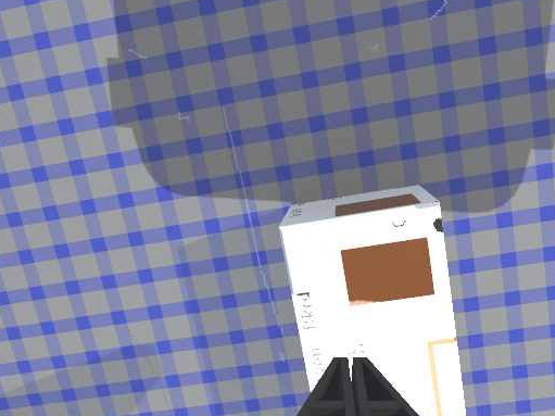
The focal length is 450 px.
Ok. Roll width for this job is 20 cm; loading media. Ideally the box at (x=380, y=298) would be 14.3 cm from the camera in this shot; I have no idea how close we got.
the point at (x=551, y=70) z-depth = 14 cm
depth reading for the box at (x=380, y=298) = 12.5 cm
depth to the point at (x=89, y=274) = 17.5 cm
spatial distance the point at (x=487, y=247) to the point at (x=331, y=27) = 9.1 cm
